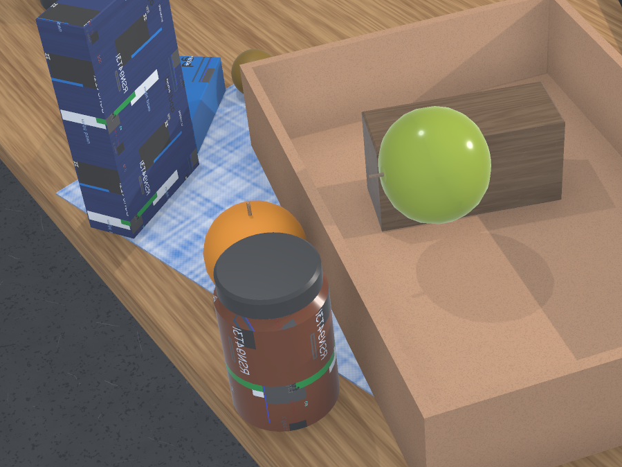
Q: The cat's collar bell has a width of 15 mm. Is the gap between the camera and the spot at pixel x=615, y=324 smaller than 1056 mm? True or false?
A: true
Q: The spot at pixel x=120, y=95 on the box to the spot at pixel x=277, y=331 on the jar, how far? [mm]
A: about 242 mm
